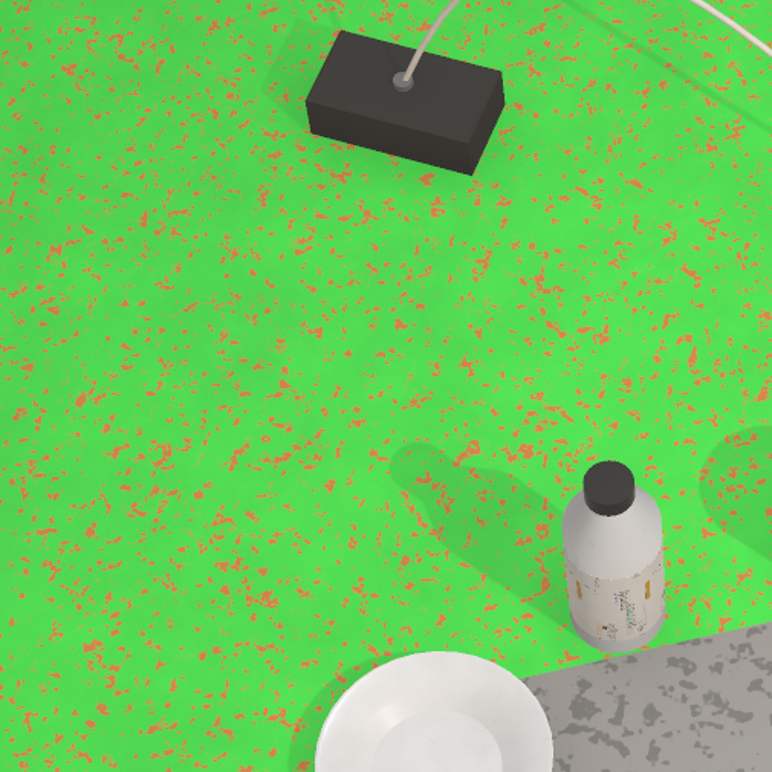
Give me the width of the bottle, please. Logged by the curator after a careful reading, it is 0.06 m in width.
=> 0.06 m
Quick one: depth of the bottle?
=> ~2.03 m
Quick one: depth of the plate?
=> ~2.08 m
